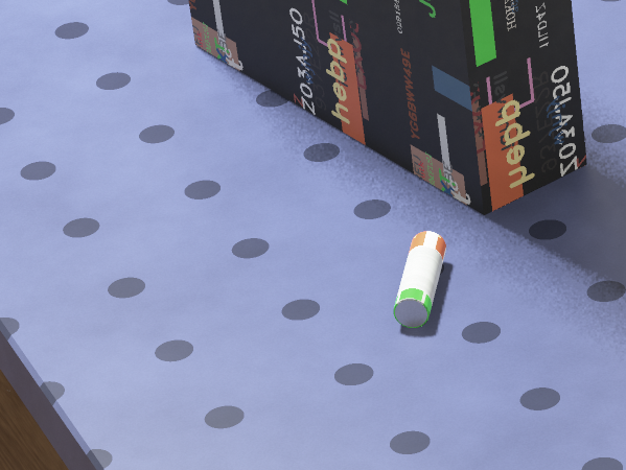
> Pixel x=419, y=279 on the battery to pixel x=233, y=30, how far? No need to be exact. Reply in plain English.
My estimate is 0.2 meters.
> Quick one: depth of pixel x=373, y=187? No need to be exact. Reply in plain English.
That's 1.8 meters.
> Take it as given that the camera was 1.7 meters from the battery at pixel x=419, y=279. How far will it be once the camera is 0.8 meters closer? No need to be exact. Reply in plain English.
It works out to 0.9 meters.
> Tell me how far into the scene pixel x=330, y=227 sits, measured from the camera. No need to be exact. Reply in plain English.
1.8 meters from the camera.
